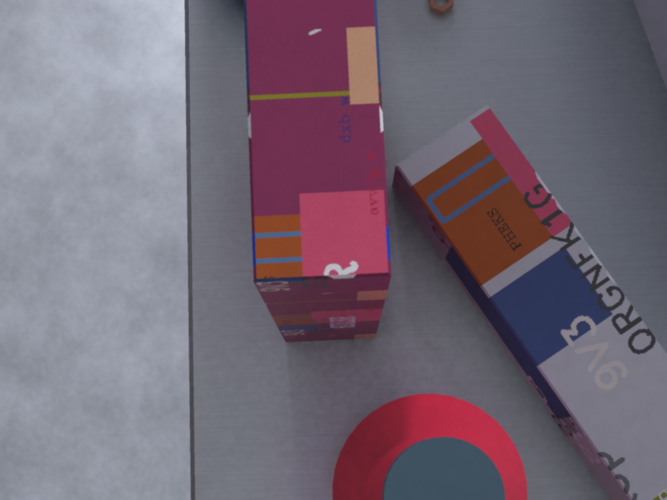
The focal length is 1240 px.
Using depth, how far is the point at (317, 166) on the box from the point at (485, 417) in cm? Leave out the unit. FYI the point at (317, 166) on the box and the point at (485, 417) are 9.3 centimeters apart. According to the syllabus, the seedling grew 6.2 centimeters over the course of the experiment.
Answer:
9.3
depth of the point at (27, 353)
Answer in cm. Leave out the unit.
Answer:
124.7
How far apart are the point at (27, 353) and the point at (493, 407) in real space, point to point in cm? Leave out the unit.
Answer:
84.6
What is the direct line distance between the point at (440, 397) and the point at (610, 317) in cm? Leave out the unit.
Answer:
11.6
